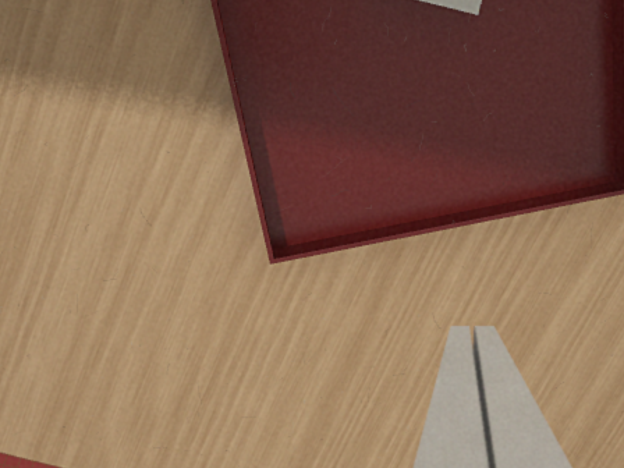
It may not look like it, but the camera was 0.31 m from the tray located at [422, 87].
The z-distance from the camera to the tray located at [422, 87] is 0.31 m.
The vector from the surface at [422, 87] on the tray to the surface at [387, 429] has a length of 0.163 m.
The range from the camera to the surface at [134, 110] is 0.307 m.
